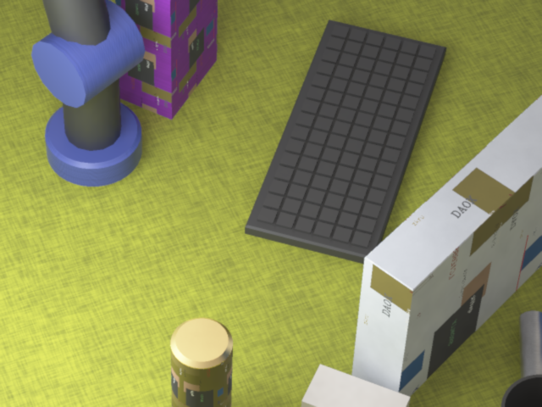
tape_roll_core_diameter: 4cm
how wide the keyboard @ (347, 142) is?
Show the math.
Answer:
Distance from the camera ≈ 193.3 cm
Edge pixels: (288, 120), (408, 162)
Apparent span = √((408 - 288)² + (162 - 120)²) = 127 px
Focal length ≈ 1910 px
Actual span = distance from the camera × apparent span / focal length = 193.3 × 127 / 1910 = 12.9 cm
